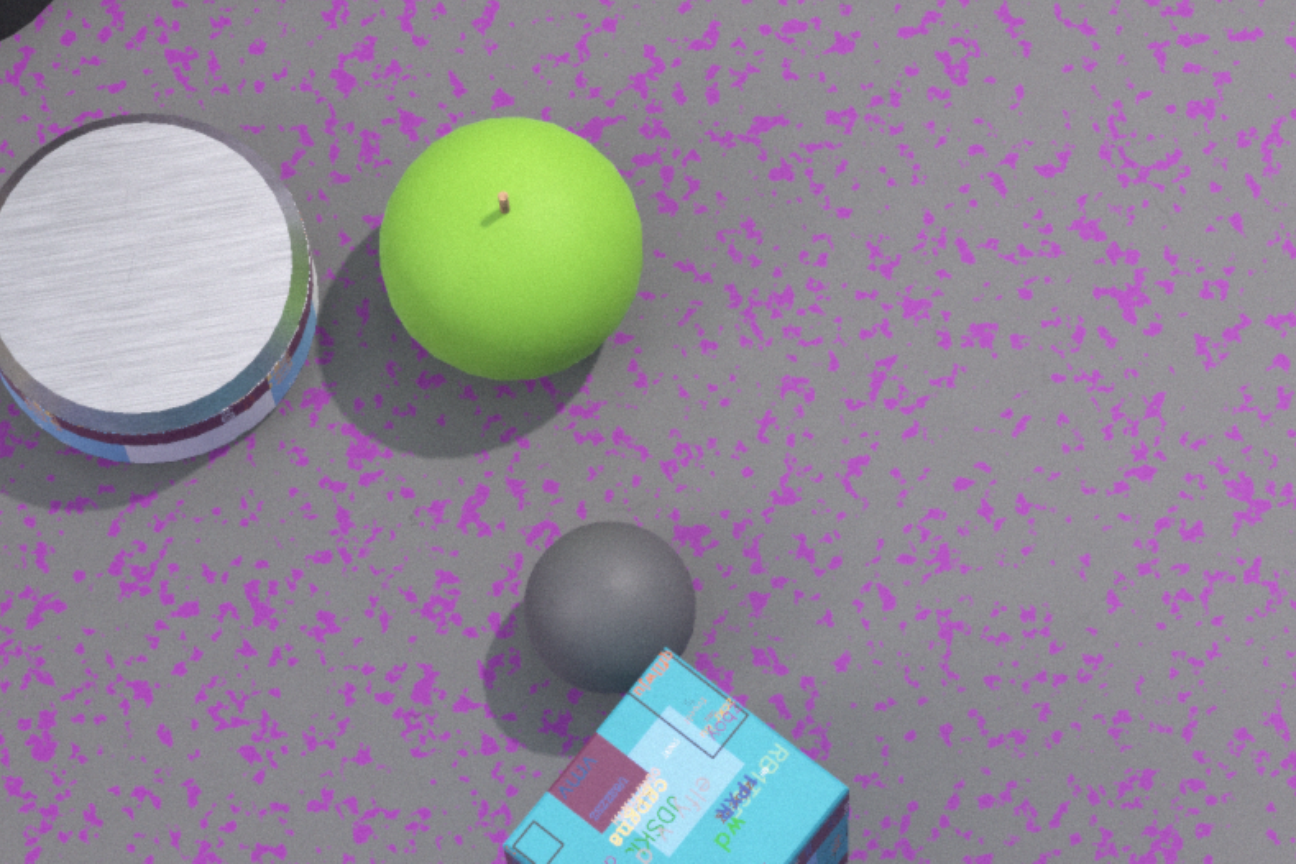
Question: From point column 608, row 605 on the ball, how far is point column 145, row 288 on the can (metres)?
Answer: Somewhere around 0.14 metres.

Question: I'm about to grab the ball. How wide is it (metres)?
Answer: It measures about 0.04 metres.

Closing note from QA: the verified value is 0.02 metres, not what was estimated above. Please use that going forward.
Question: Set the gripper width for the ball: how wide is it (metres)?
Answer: Based on your figure, 0.02 metres.

